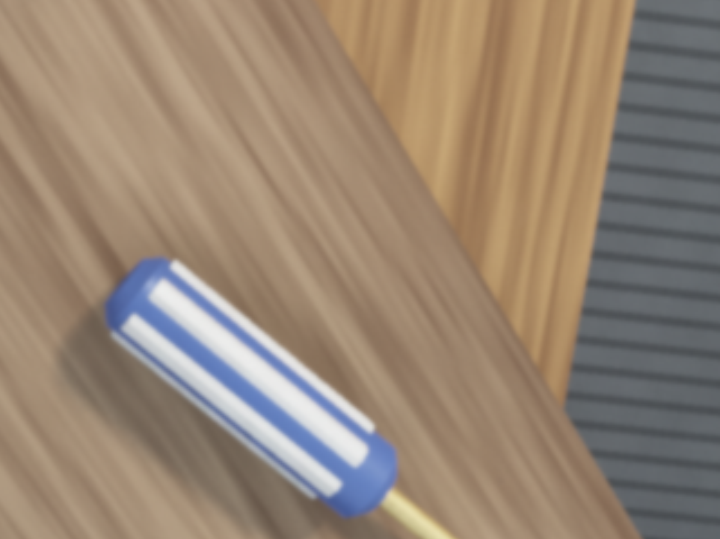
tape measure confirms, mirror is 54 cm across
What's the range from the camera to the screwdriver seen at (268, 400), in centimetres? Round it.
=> 21 cm
